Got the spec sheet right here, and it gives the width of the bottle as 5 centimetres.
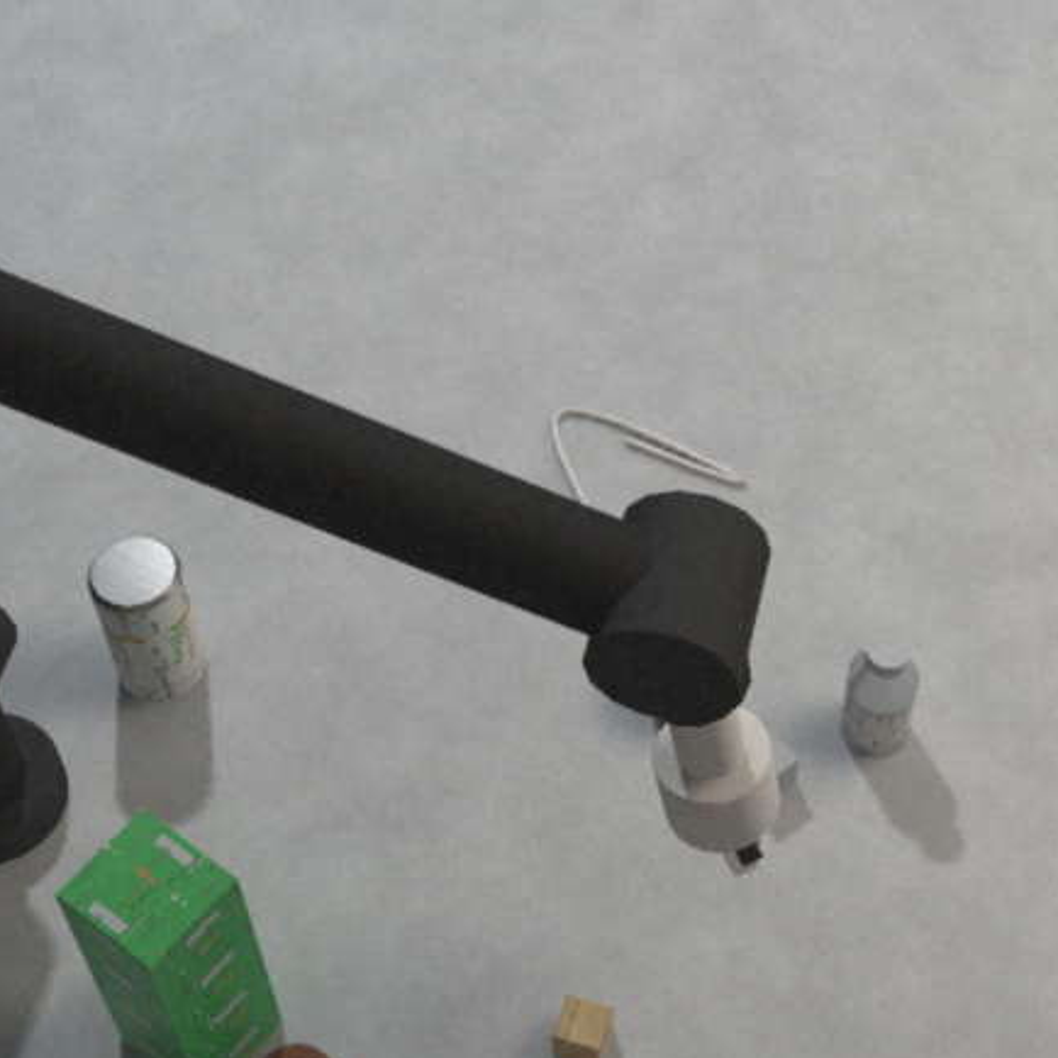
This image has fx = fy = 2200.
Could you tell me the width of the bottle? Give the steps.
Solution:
Real size ≈ 5.0 cm (as stated)
Answer: 5.0 cm
